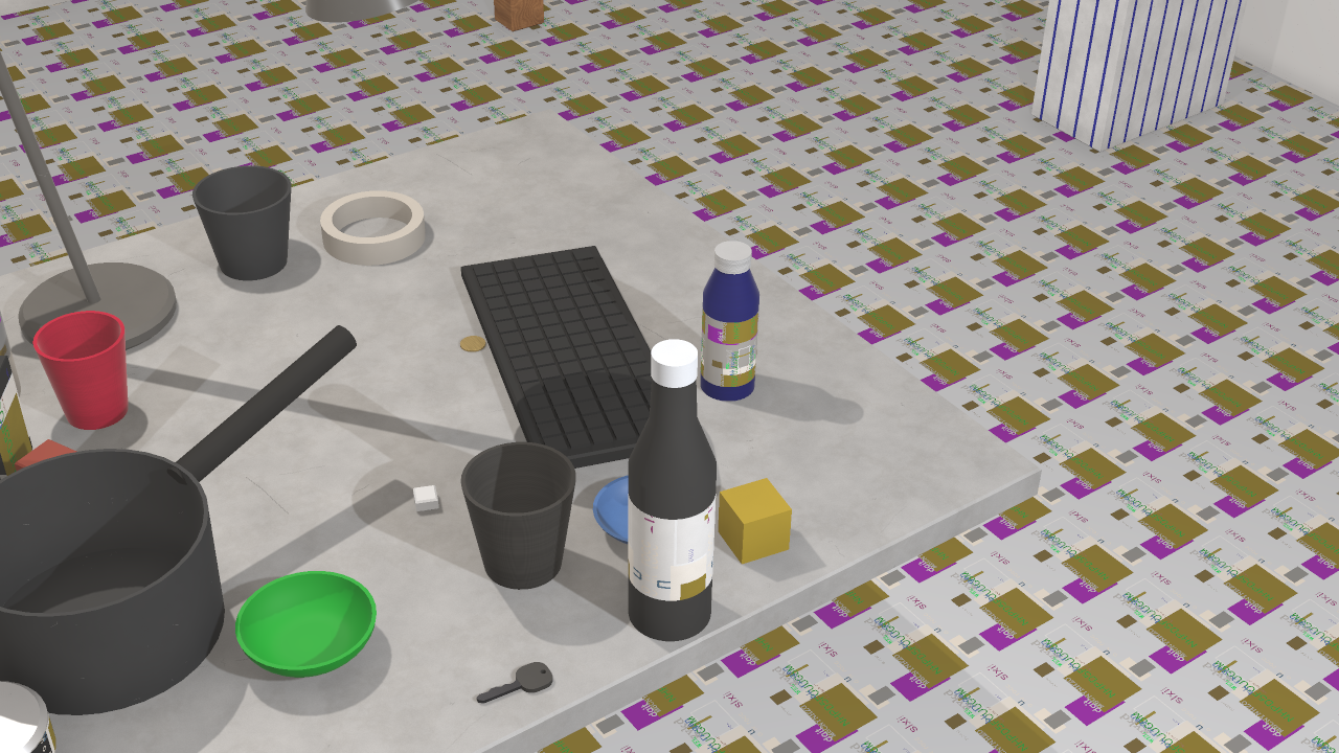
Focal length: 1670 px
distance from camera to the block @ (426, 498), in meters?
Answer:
1.291 metres
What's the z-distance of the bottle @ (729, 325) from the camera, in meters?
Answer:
1.366 metres
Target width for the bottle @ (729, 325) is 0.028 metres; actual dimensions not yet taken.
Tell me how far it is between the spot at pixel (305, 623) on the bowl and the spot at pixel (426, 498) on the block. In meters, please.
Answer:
0.148 metres
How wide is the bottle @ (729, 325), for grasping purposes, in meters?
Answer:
0.045 metres
